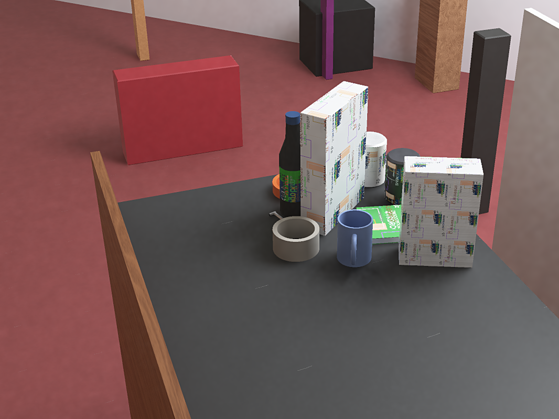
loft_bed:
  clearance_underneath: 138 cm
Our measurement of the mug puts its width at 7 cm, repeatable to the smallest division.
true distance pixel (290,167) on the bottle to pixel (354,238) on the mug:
25 cm
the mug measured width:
7 cm
